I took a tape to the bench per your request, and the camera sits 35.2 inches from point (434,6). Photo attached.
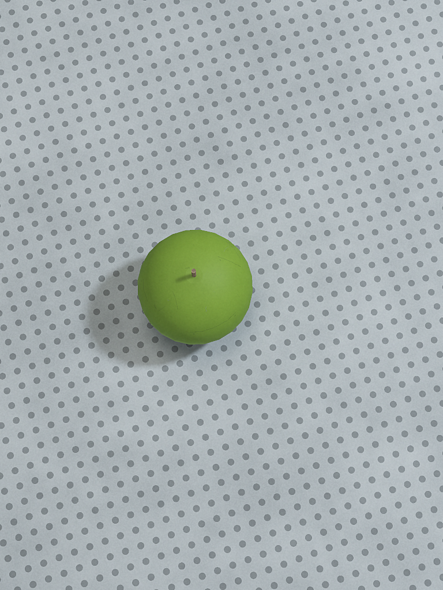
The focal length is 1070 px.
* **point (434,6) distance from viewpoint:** 35.2 inches
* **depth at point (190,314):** 30.2 inches
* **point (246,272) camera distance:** 30.9 inches
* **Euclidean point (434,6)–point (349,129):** 5.2 inches
